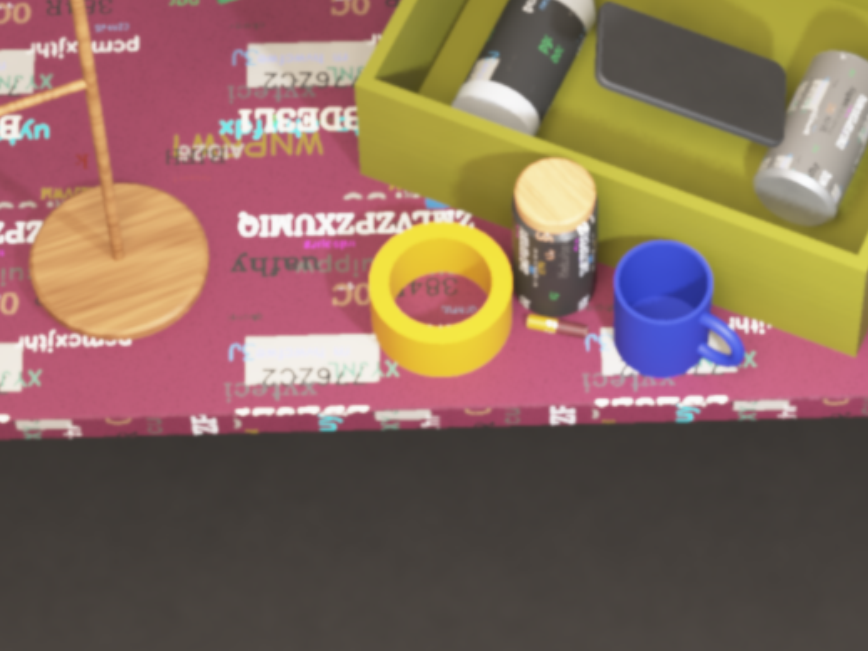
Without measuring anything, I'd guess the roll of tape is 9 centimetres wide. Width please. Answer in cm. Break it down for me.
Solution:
Depth: about 307.7 cm
Endpoints: (370, 299), (510, 299)
Span in pixels = 510 - 370 = 140 px
Focal length: about 4240 px
Real span = depth * span in pixels / focal length = 307.7 * 140 / 4240 = 10.2 cm
